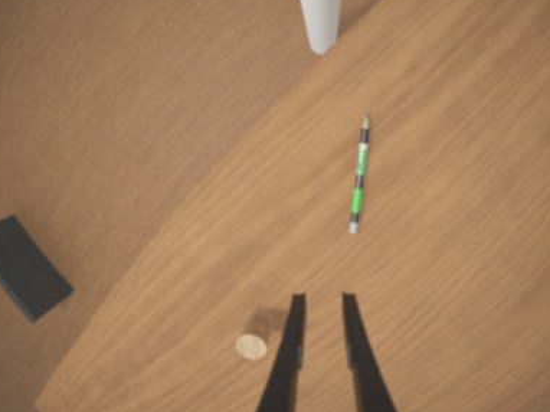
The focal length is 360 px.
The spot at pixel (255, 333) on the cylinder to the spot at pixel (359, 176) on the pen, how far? Approximately 19.6 centimeters
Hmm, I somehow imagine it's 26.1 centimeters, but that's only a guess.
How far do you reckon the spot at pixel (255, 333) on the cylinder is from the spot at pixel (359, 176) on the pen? Approximately 19.6 centimeters
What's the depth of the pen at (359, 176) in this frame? Approximately 35.6 centimeters
